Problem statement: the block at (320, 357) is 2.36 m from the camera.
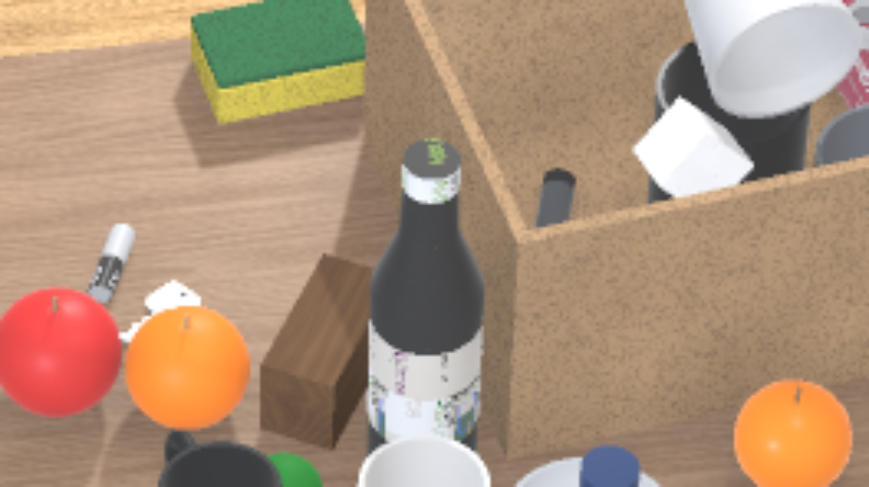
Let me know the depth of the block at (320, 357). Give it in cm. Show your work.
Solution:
Depth ≈ 236.0 cm (given)
Answer: 236.0 cm
